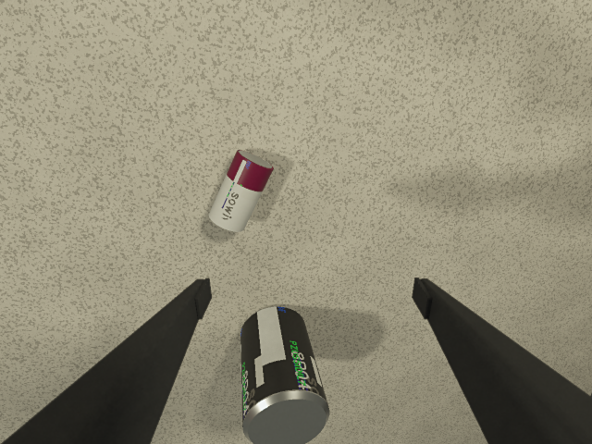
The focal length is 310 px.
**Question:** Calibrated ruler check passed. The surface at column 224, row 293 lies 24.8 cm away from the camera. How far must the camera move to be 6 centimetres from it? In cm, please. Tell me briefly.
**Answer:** Going by the figure you gave, it's 18.8 centimetres.

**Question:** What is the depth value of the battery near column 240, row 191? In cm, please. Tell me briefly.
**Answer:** It's 18.9 centimetres away.

